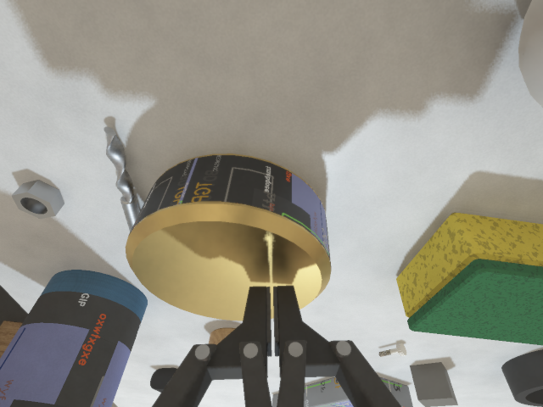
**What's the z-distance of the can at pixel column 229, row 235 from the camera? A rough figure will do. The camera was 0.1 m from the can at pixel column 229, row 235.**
0.1 m

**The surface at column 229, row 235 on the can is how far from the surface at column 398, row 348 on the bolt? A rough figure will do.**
0.21 m

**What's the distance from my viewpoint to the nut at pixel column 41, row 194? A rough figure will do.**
0.13 m

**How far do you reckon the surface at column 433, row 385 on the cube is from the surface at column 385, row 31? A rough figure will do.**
0.3 m

